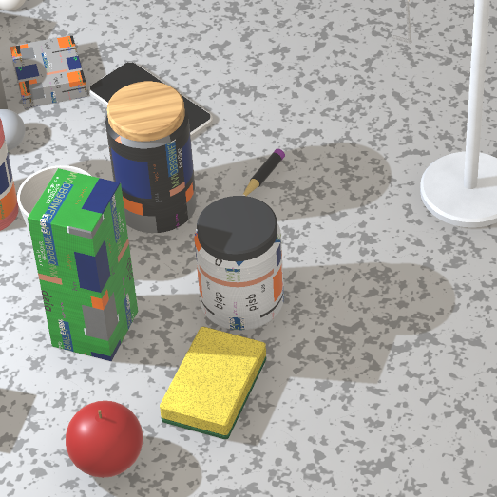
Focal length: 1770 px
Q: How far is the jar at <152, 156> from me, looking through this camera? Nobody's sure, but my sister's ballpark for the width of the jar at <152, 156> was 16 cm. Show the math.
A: Actual size ≈ 8.3 cm
Edges: (112, 160), (191, 153)
Apparent size = √((191 - 112)² + (160 - 153)²) = 79 px
Depth = focal length · actual size / apparent size = 1770 · 8.3 / 79 = 186.0 cm
